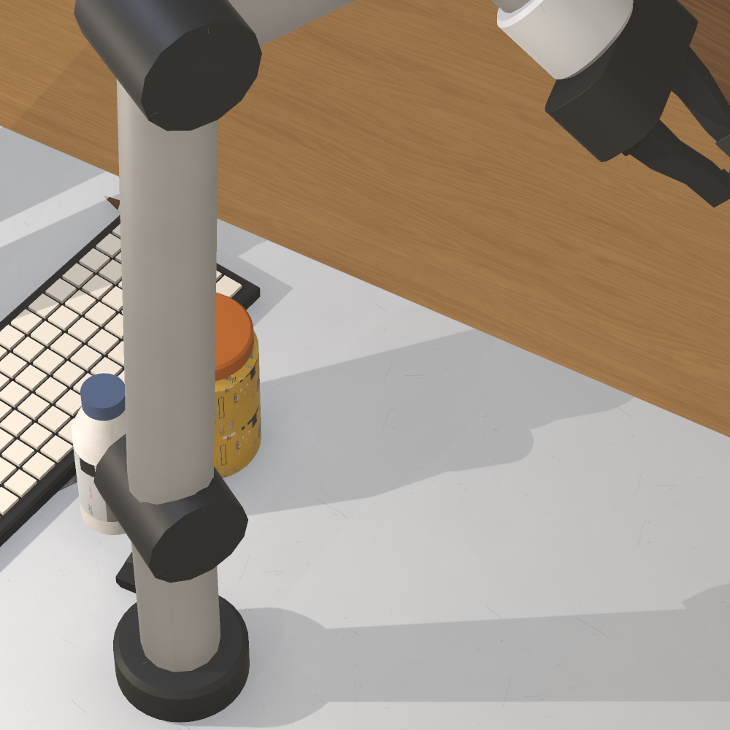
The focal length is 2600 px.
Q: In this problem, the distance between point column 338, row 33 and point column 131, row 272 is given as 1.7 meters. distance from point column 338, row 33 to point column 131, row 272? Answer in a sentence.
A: The straight-line distance between point column 338, row 33 and point column 131, row 272 is 1.7 meters.
